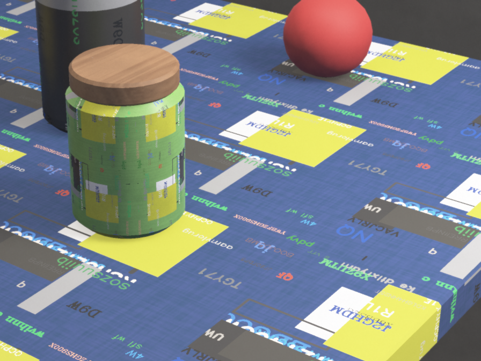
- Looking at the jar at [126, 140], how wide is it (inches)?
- I'd estimate 2.9 in.
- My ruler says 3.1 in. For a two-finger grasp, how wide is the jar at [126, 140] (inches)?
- 3.1 in
